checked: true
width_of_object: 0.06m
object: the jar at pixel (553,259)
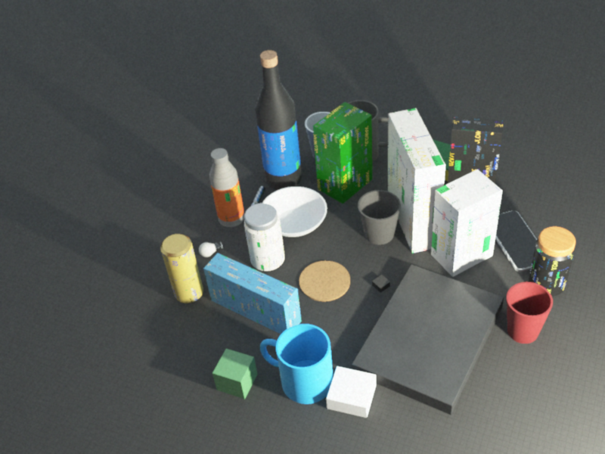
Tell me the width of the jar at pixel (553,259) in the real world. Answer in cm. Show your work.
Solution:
Real span = 6.0 cm, as given
So the width is 6.0 cm.
